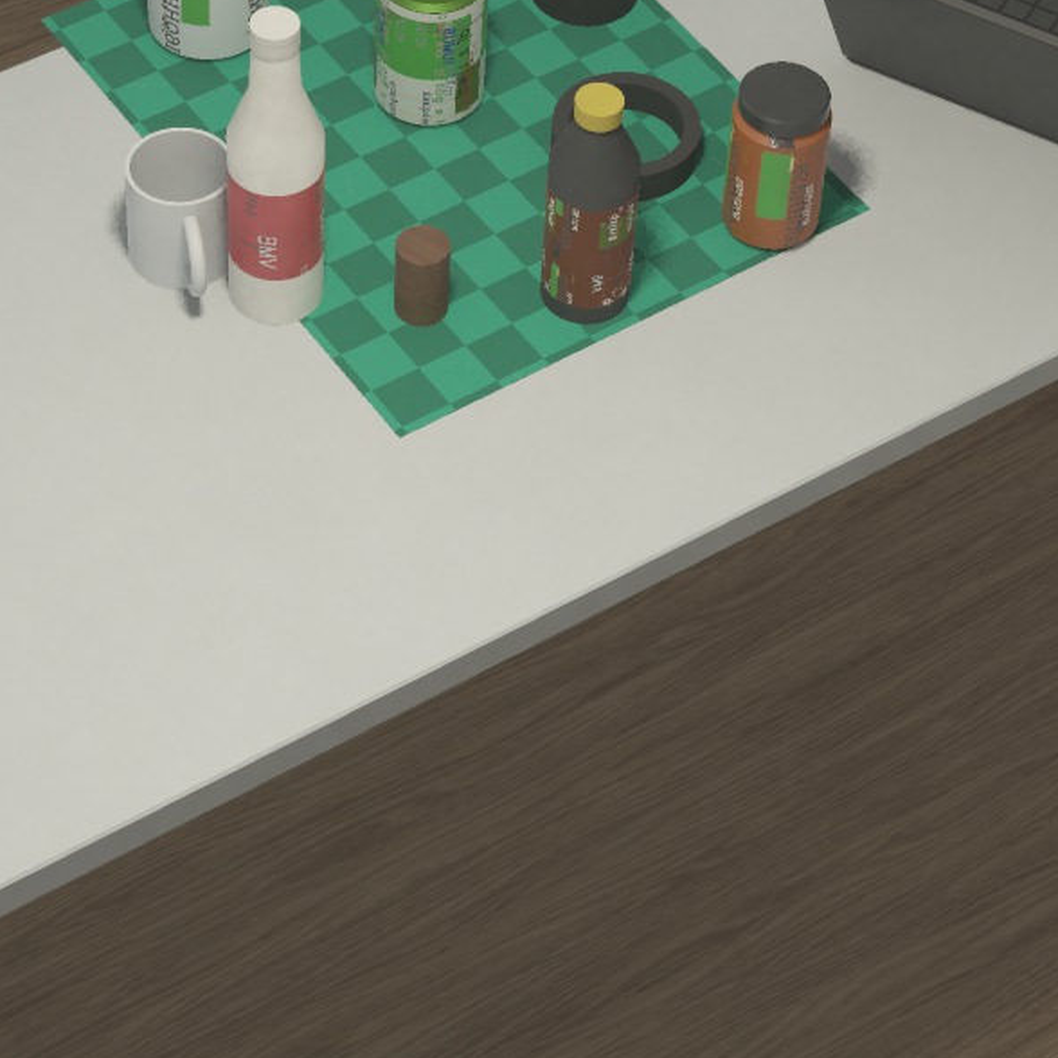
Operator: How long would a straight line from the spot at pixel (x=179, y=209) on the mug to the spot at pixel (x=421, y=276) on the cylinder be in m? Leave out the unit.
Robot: 0.16
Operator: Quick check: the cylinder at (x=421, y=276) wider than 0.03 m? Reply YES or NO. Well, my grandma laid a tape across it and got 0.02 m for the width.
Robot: NO
